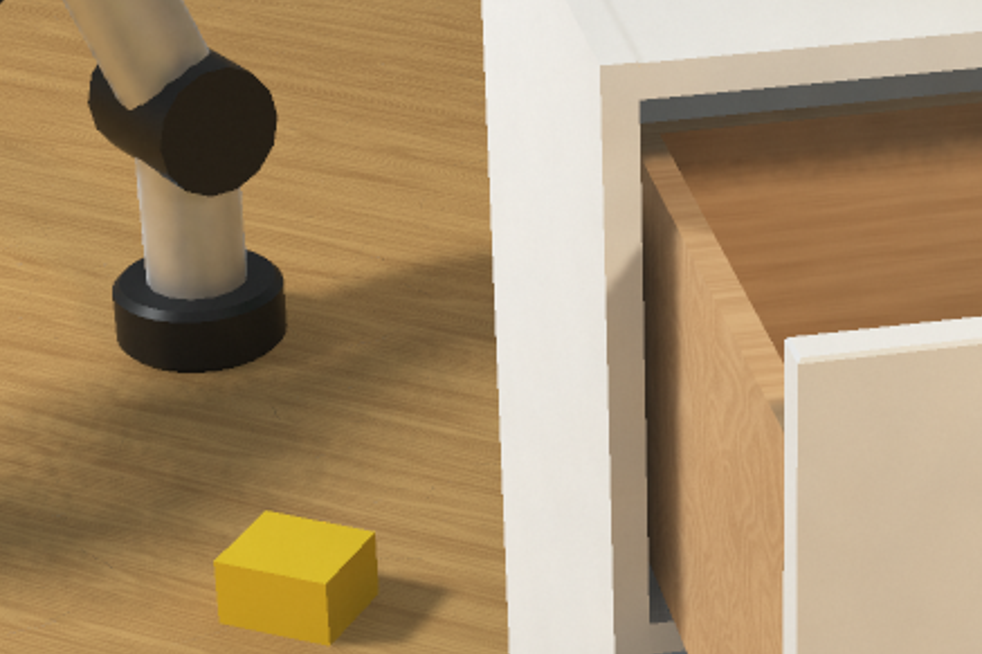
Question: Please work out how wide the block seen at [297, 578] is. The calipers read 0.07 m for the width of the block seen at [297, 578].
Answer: 0.07 m

